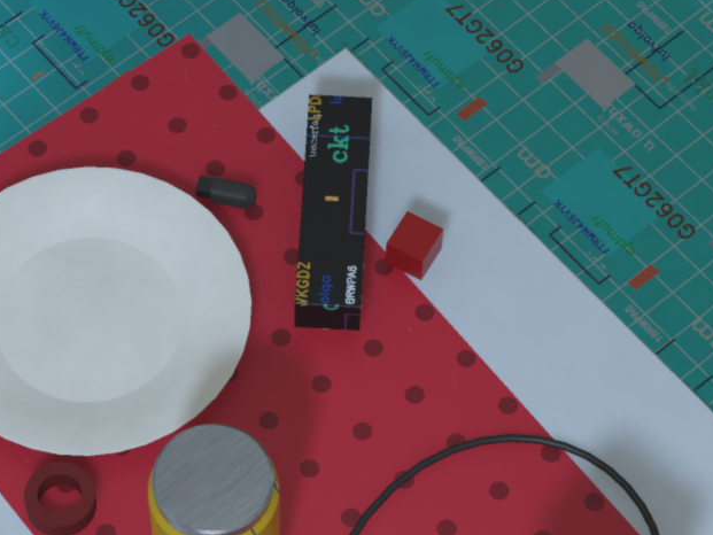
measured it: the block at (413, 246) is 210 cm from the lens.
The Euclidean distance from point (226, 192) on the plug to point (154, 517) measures 34 cm.
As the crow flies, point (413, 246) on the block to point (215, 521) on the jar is 33 cm.
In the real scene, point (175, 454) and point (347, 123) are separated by 37 cm, point to point.
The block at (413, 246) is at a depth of 210 cm.
